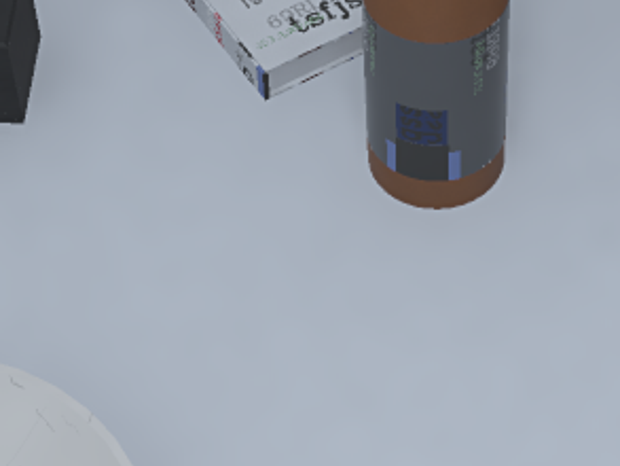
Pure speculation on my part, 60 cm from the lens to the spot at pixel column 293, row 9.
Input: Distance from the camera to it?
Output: 80.6 cm
